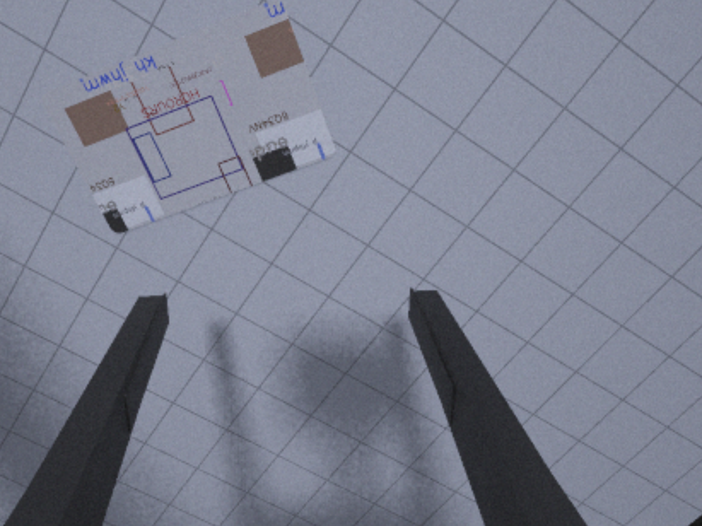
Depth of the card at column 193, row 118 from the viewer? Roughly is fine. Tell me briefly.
That's 19 centimeters.
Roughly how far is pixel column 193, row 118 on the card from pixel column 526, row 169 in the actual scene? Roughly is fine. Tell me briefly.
About 12 centimeters.
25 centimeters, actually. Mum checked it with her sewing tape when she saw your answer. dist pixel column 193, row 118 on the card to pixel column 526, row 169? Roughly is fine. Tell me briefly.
It's 25 centimeters.
